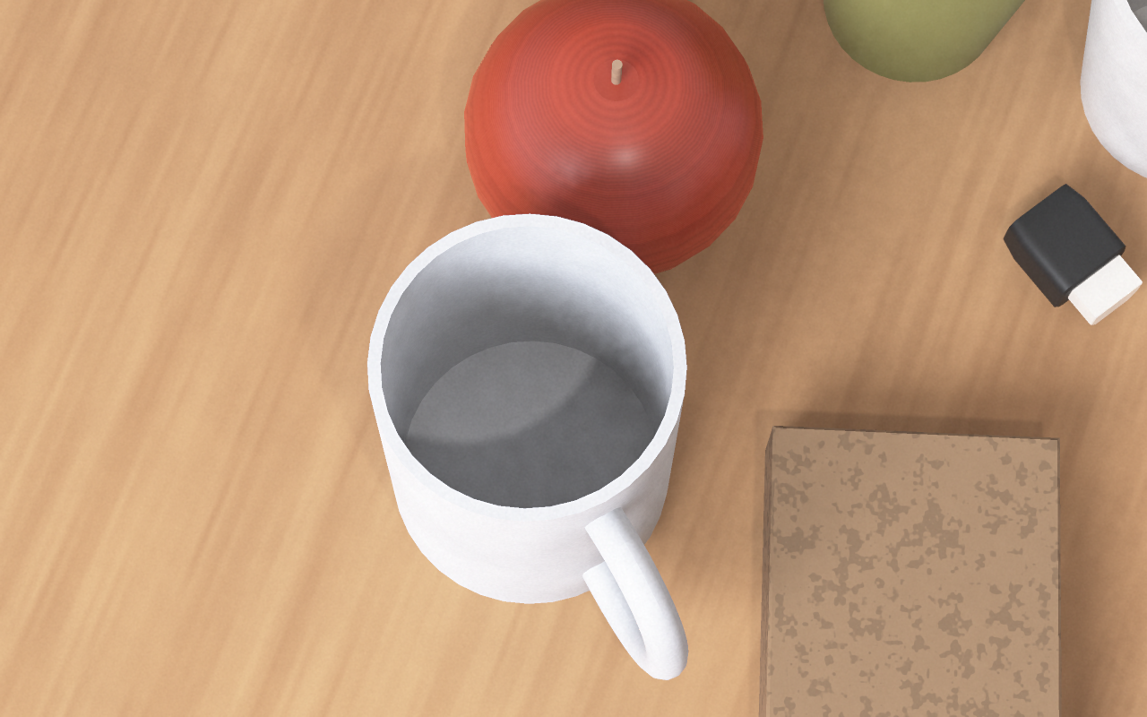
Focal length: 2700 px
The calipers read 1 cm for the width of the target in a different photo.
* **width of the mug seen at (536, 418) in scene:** 6.7 cm
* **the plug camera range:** 71.4 cm
